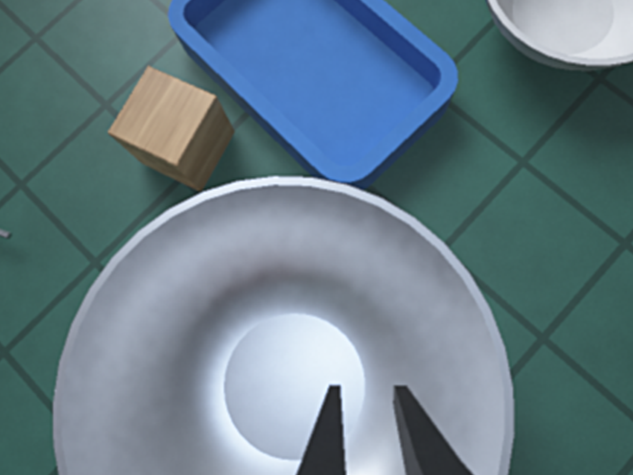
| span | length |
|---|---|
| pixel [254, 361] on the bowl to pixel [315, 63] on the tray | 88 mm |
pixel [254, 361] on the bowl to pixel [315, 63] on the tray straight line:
88 mm
